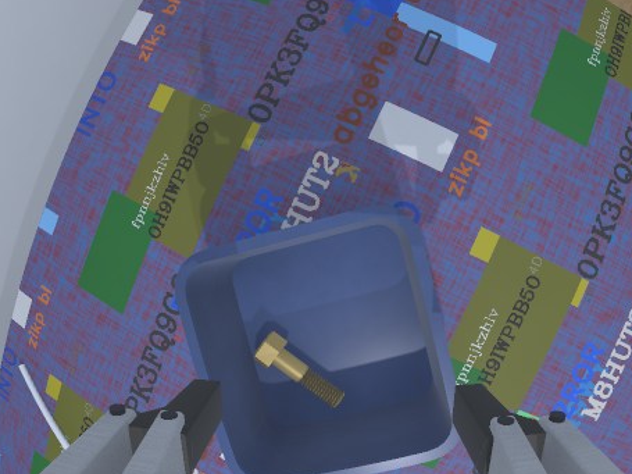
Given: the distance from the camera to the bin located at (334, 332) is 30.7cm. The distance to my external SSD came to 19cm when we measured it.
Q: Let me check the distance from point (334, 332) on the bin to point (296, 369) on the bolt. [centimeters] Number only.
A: 3.7
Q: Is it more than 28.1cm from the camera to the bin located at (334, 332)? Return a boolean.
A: True
